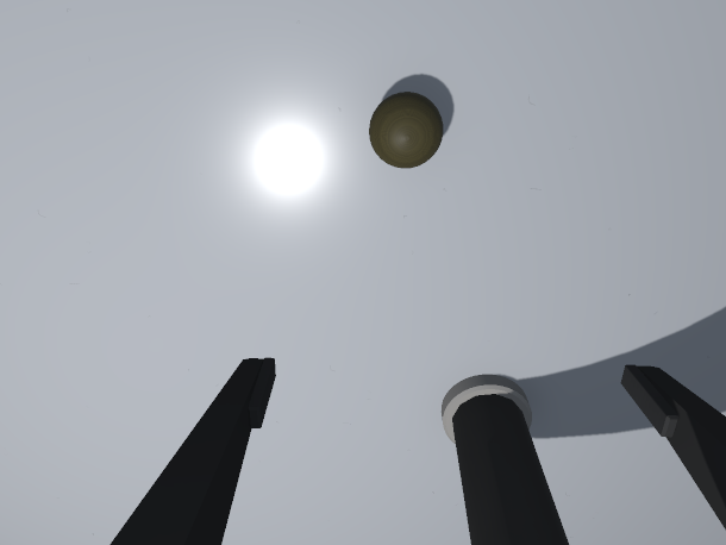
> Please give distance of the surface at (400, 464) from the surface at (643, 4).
approx 49 cm
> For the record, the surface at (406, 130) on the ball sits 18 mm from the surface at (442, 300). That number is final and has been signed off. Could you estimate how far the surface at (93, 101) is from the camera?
Looks like 43 cm.
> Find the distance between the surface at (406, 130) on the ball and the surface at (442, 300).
Roughly 18 cm. The 18 mm figure must have the wrong number or unit.
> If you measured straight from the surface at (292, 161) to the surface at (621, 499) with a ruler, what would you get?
Roughly 52 cm in a straight line.
